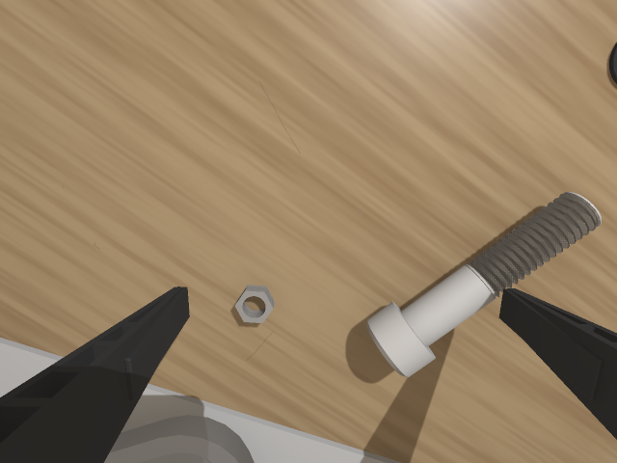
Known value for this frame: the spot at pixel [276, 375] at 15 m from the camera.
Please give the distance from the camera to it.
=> It looks closer to 15.2 cm, so I'd double-check that 15 m.
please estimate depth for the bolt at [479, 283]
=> Maybe 12.4 cm.
